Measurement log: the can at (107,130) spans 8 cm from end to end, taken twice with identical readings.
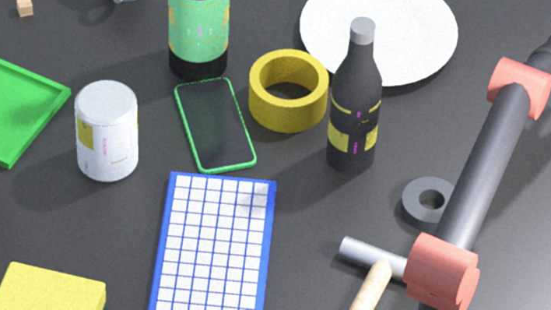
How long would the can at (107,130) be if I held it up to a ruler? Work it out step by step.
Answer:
Actual size = 8.0 cm (your figure)
So the length is 8.0 cm.
